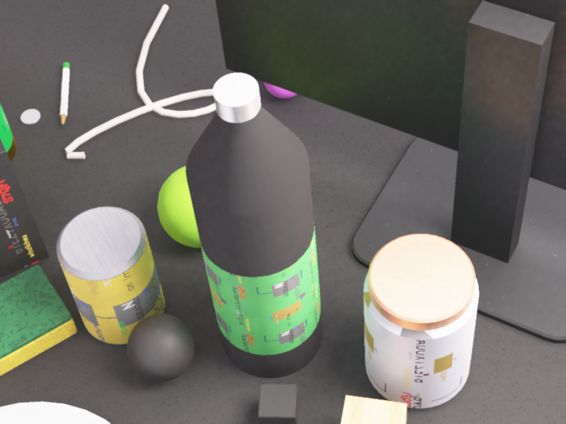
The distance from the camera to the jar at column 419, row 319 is 83 cm.
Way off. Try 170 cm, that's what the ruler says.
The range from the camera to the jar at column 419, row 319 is 170 cm.
